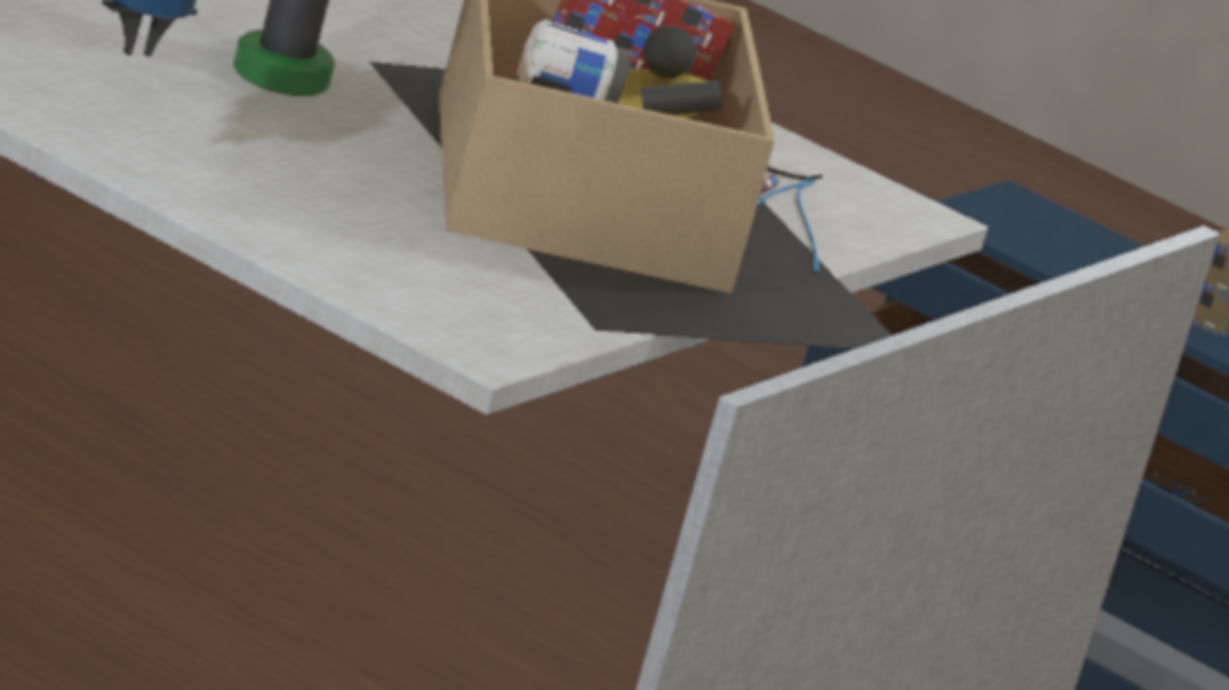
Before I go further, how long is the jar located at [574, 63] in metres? 0.11
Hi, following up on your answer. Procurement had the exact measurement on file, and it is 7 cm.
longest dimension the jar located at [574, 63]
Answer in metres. 0.07
